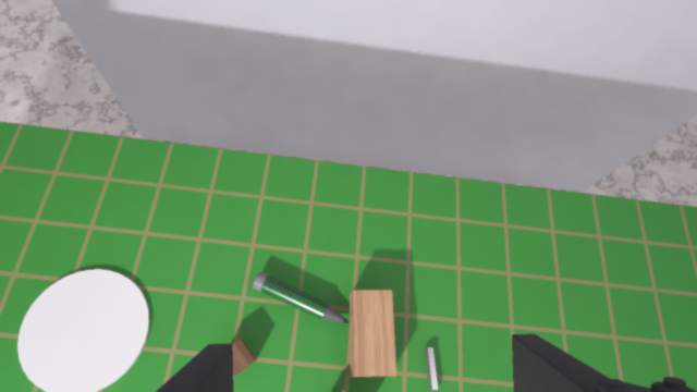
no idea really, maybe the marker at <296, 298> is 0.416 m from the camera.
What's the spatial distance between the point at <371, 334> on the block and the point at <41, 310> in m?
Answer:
approx 0.278 m
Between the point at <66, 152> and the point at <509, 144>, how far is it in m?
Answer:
approx 0.891 m
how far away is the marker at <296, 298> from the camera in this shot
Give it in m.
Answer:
Roughly 0.374 m from the viewpoint.
